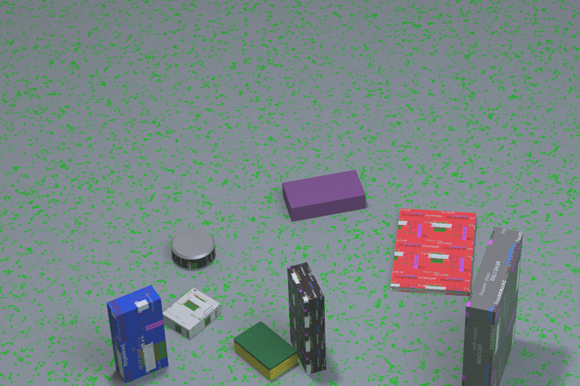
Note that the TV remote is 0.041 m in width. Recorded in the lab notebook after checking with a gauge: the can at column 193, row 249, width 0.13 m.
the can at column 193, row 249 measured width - 0.13 m
